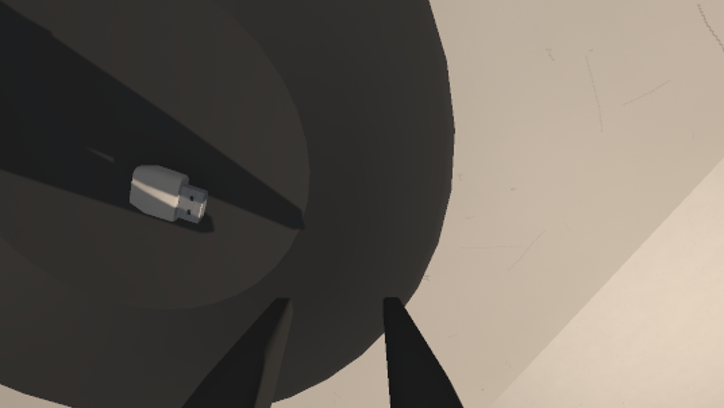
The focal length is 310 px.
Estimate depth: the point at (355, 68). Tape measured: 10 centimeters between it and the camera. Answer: 10 centimeters.
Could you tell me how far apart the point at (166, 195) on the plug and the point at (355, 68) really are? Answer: 8.4 centimeters.
